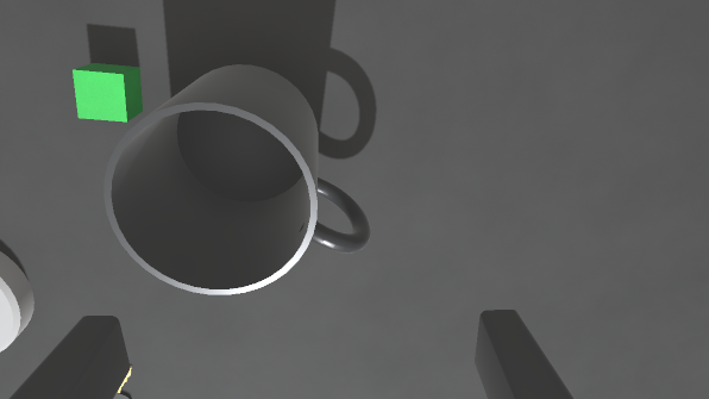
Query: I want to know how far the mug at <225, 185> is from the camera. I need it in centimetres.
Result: 30.8
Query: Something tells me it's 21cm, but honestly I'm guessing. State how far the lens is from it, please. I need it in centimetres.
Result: 30.8
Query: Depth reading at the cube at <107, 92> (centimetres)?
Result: 26
